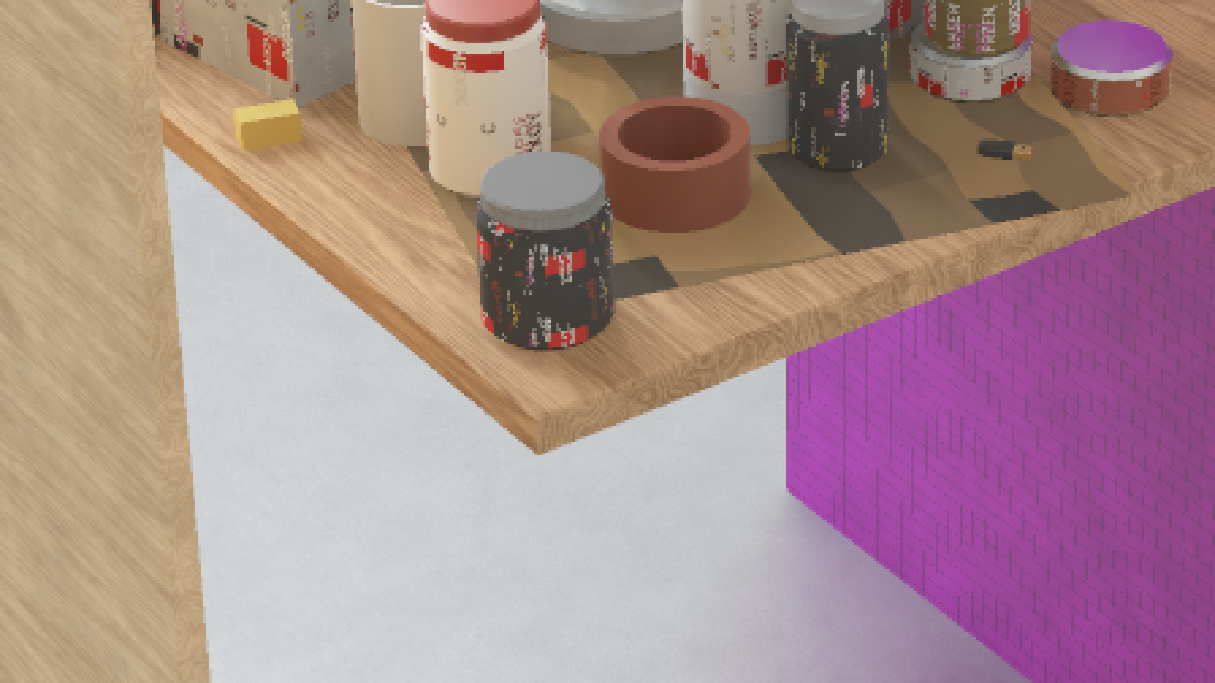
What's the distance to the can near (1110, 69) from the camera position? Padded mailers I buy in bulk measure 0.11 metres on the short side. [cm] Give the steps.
True size ~ 8.3 cm
Endpoints: (1050, 69), (1170, 69)
Size in the image = 1170 - 1050 = 120 px
Focal length ~ 4250 px
Depth = focal length * true size / size in the image = 4250 * 8.3 / 120 = 294.0 cm
